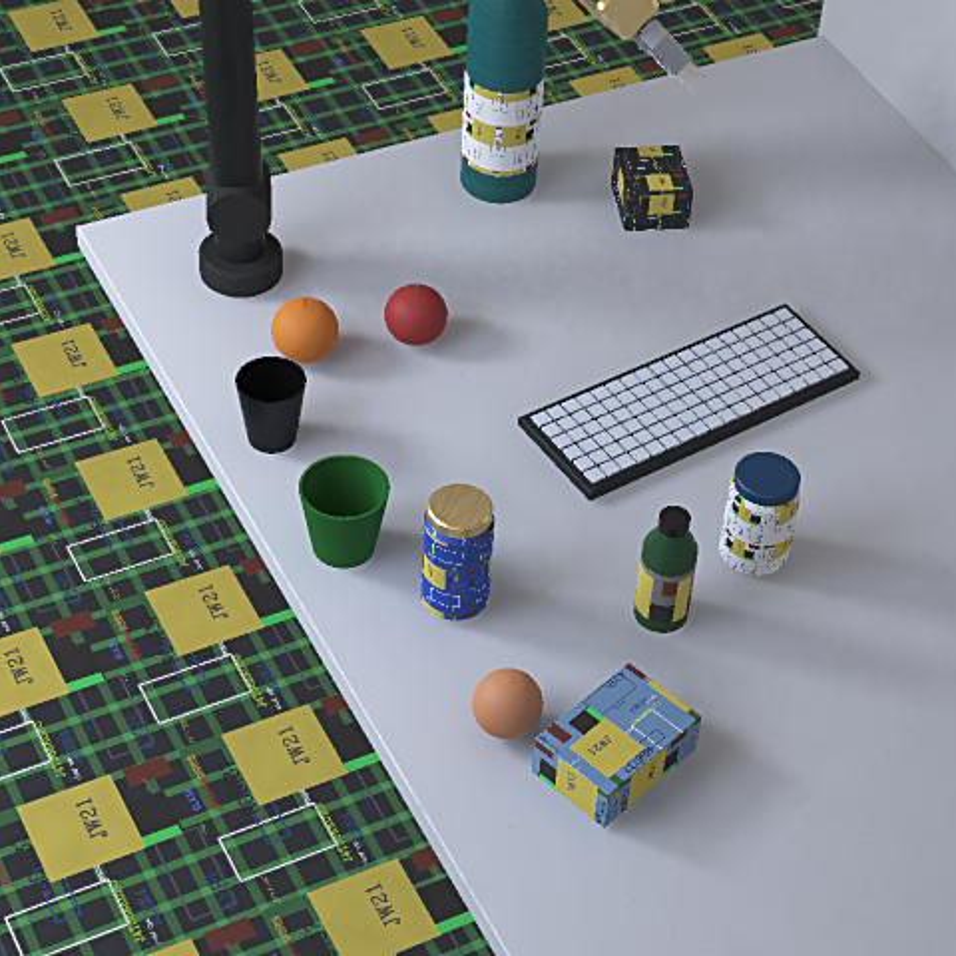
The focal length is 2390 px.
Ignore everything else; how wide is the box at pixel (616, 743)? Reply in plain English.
Just about 0.4 feet.
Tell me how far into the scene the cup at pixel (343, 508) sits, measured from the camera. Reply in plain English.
Depth: 7.7 feet.
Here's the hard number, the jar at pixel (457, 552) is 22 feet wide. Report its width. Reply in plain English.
That 22 feet doesn't fit this picture. I'd estimate 0.2 feet.
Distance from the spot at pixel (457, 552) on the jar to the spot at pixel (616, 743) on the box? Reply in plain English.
Straight line: 0.8 feet.
